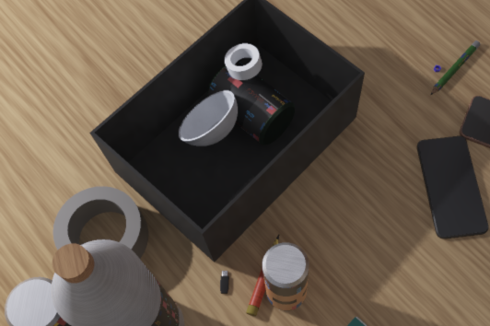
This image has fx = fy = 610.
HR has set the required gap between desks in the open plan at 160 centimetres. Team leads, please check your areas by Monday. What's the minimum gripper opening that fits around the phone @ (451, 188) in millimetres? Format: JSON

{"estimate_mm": 74}

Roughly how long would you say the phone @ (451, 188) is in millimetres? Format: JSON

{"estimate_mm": 149}

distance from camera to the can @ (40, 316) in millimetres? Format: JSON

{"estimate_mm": 679}

